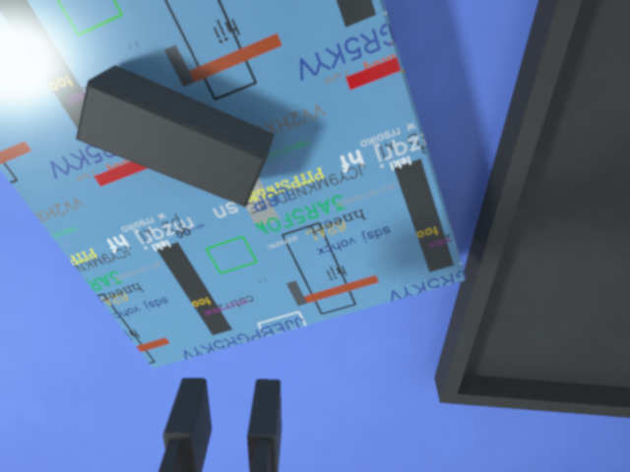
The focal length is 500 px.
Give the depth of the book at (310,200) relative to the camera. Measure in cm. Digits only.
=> 18.6
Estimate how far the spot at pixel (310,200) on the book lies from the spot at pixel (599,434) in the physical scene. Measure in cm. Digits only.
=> 23.5
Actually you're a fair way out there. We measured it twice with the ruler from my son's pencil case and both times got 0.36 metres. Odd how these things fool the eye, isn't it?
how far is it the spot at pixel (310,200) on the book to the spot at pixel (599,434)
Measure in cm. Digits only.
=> 36
